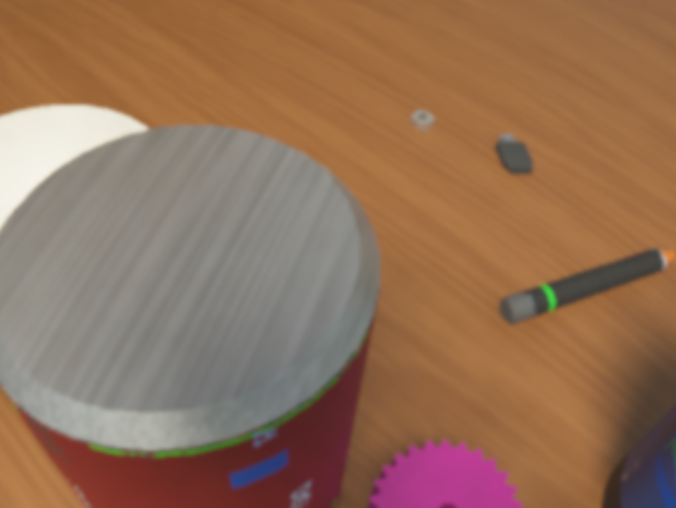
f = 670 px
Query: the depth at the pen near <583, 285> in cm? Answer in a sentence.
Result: The z-distance from the camera to the pen near <583, 285> is 24.7 cm.
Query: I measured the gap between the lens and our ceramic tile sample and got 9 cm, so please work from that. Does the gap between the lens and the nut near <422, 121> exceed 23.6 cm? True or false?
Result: True.
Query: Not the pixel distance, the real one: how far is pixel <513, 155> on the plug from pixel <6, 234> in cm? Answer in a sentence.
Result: The straight-line distance between pixel <513, 155> on the plug and pixel <6, 234> is 24.3 cm.
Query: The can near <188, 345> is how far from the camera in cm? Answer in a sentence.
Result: Measured from the camera, the can near <188, 345> is 9.9 cm away.
